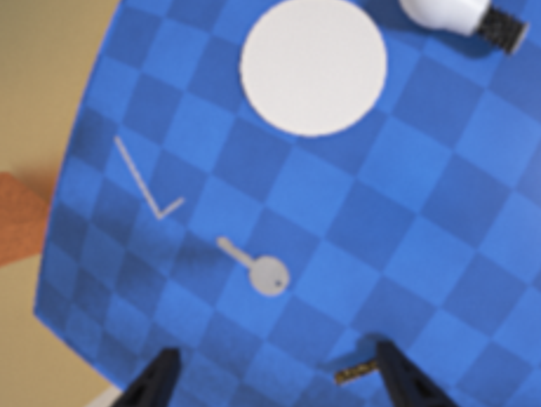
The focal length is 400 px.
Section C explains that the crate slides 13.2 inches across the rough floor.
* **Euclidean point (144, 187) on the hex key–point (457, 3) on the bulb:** 9.4 inches
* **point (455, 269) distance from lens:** 8.8 inches
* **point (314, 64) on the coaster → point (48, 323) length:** 13.9 inches
